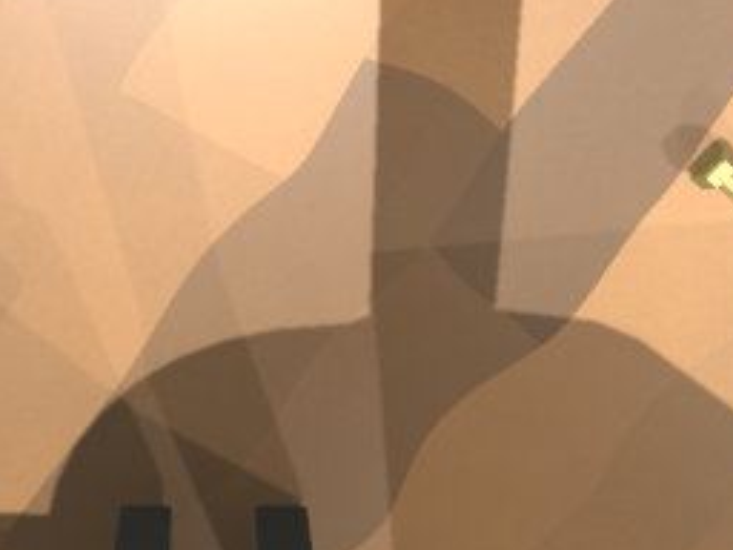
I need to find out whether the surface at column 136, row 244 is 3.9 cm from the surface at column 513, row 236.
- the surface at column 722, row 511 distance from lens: 16.1 cm.
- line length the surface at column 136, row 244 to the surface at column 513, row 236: 4.5 cm.
